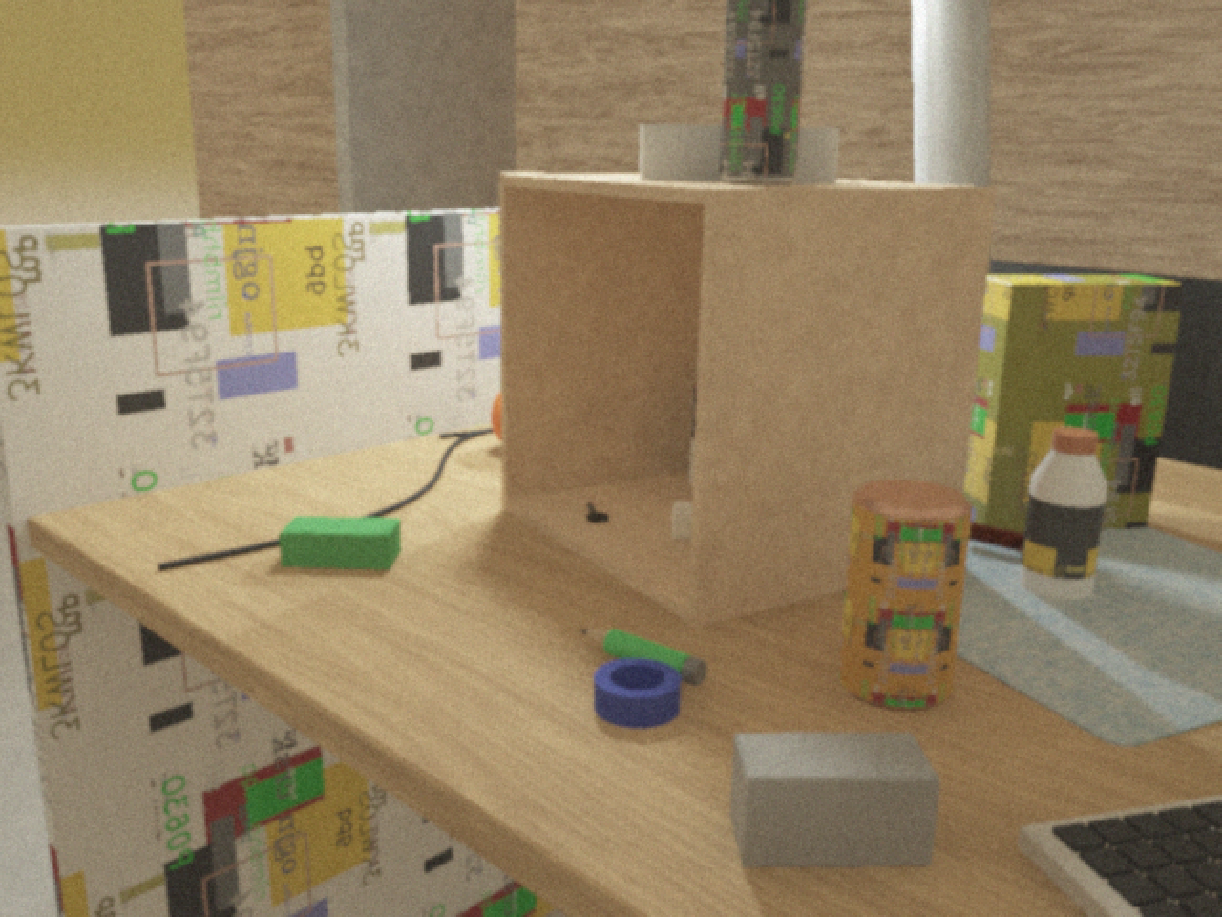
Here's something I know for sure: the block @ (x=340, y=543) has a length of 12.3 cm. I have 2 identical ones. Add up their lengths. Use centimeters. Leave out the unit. 24.6
